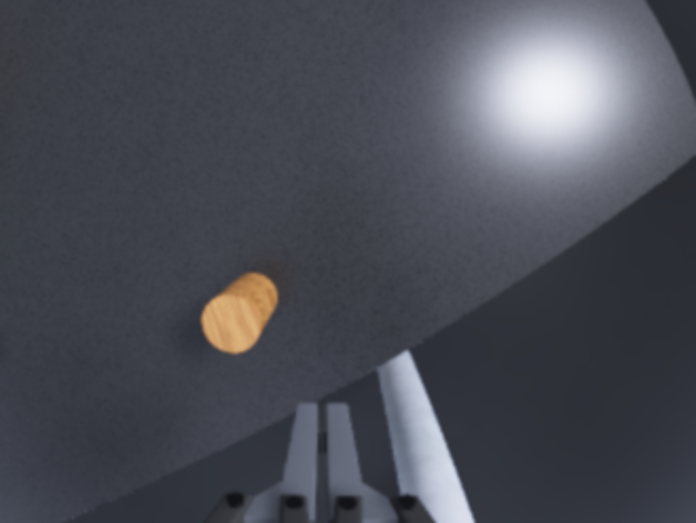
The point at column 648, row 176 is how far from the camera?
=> 264 millimeters
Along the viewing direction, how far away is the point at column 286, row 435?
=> 1134 millimeters
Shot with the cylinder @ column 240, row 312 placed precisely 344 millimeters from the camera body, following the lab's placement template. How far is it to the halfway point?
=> 172 millimeters
